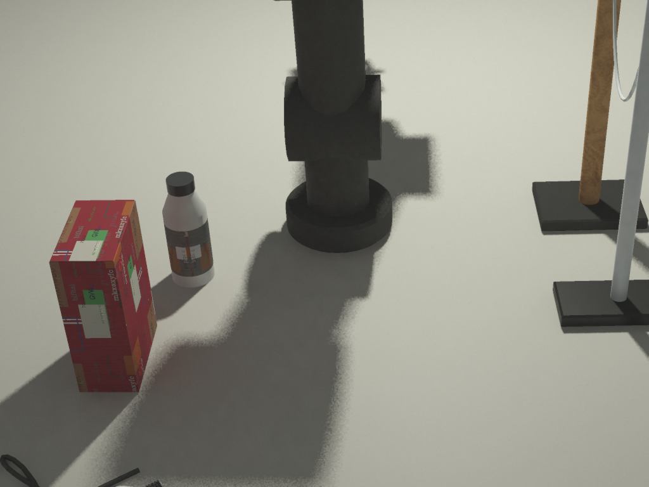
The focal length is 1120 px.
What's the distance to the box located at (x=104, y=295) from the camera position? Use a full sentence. In camera coordinates, the box located at (x=104, y=295) has a depth of 1034 millimeters.
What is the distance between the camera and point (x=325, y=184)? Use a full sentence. Along the camera's viewing axis, point (x=325, y=184) is 1256 millimeters out.
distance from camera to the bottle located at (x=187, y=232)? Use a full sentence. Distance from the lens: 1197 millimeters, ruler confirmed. The depth of the bottle located at (x=187, y=232) is 1197 millimeters.
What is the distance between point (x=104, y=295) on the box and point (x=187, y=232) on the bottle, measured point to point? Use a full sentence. In the real scene, point (x=104, y=295) on the box and point (x=187, y=232) on the bottle are separated by 182 millimeters, point to point.
